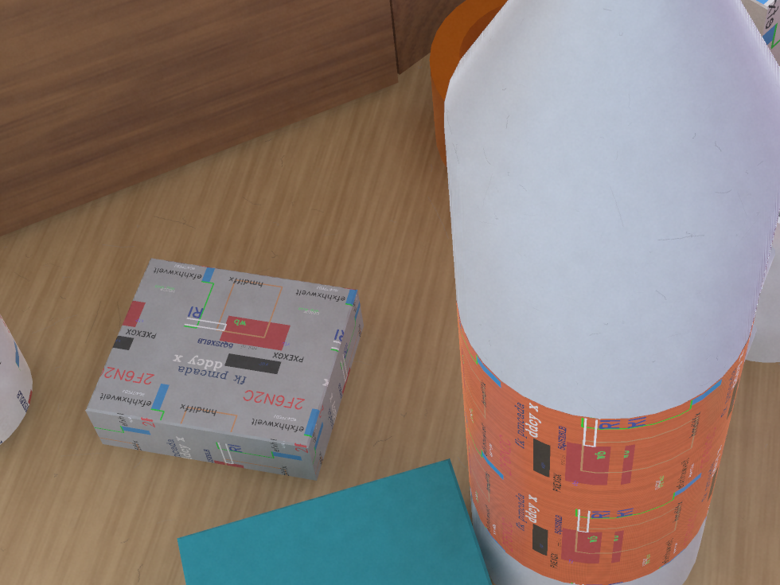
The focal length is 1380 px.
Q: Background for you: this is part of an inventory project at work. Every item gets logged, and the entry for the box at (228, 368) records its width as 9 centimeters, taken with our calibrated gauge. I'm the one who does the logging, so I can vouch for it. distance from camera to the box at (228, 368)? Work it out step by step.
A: Real size: about 9.0 cm (from the question)
Opposite edges: (113, 346), (345, 386)
Size in the image = sqrt((345 - 113)^2 + (386 - 346)^2) = 235 px
Depth = focal length * real size / size in the image = 1380 * 9.0 / 235 = 52.9 cm
